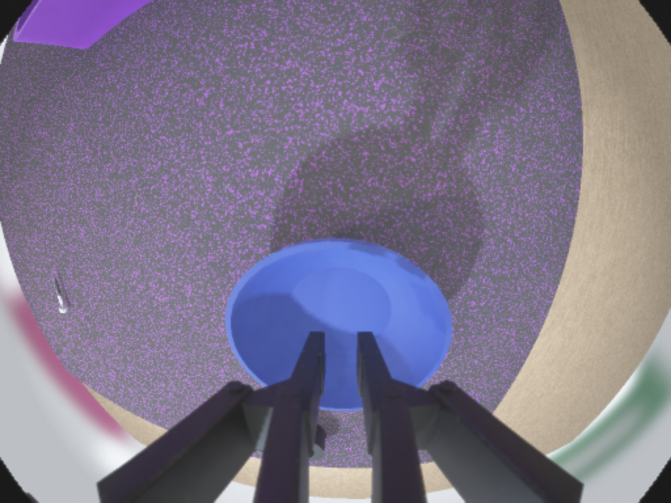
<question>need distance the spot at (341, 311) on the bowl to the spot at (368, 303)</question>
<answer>I get 17 mm.</answer>
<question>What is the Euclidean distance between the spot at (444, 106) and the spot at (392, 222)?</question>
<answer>About 68 mm, straight-line.</answer>
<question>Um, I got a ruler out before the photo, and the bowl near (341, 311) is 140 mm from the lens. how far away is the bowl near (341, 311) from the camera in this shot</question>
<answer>It's 140 mm.</answer>
